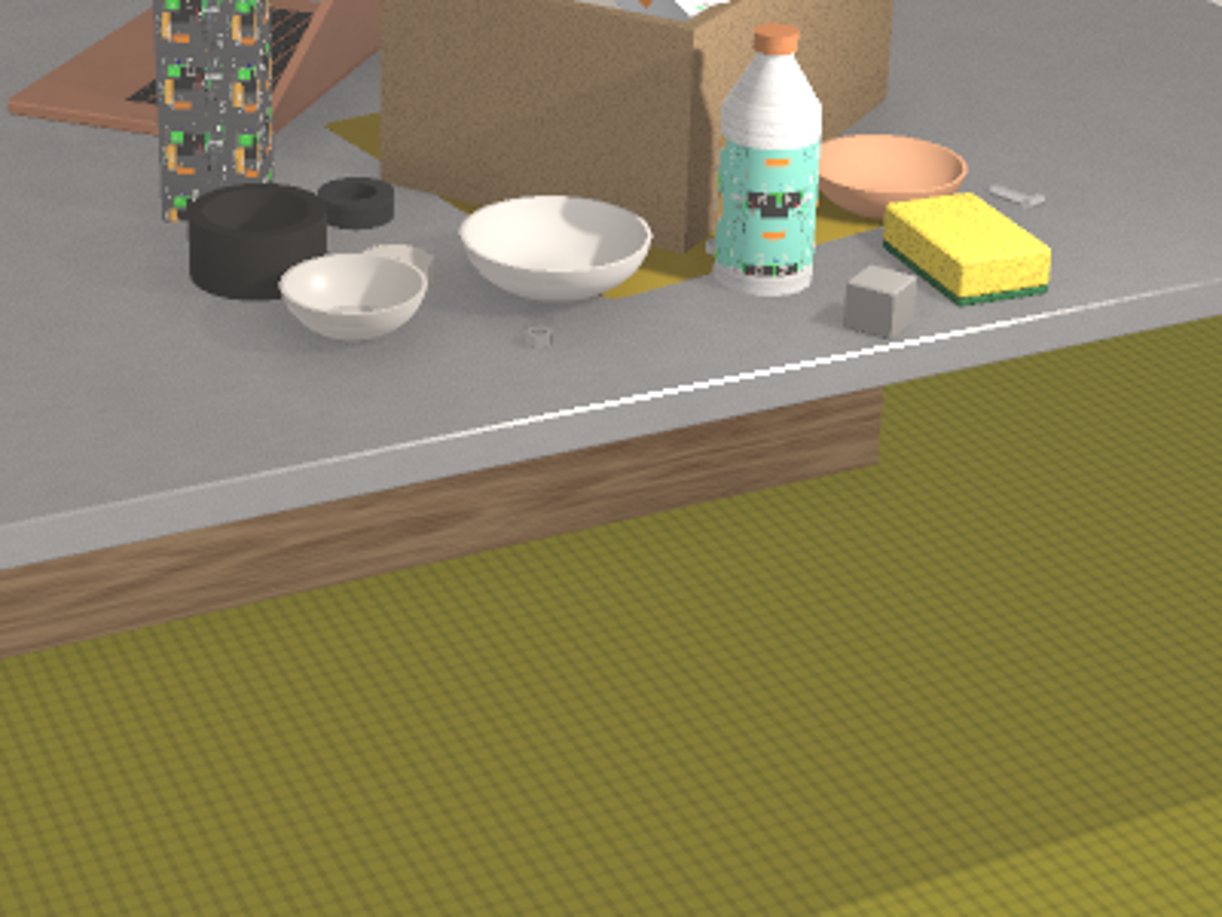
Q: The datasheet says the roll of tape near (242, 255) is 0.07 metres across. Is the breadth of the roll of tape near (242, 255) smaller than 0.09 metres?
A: yes
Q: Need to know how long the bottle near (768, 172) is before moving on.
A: 0.14 metres end to end.
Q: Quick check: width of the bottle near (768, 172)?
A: 0.05 metres wide.
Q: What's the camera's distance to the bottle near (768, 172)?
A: 1.29 metres from the camera.
